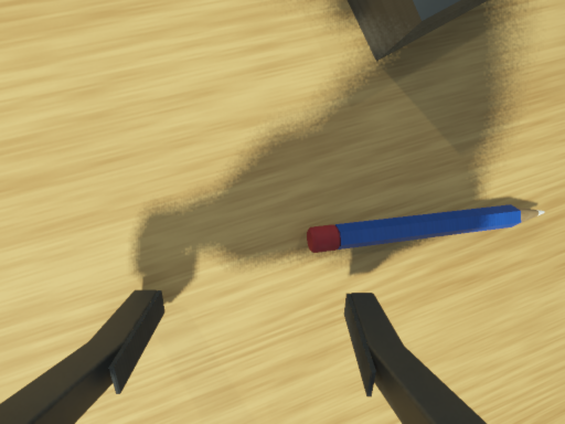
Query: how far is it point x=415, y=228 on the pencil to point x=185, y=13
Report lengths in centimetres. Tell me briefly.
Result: ~12.6 cm
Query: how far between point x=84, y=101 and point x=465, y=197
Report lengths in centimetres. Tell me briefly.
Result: Roughly 16.8 cm in a straight line.
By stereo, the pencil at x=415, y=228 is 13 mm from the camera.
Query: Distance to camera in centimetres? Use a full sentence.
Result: Roughly 12.7 cm. The 13 mm figure must have the wrong number or unit.
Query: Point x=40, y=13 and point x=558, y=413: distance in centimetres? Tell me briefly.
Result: My estimate is 30.3 cm.
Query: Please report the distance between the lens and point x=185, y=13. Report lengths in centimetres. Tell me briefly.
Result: Its depth is about 11.4 cm.
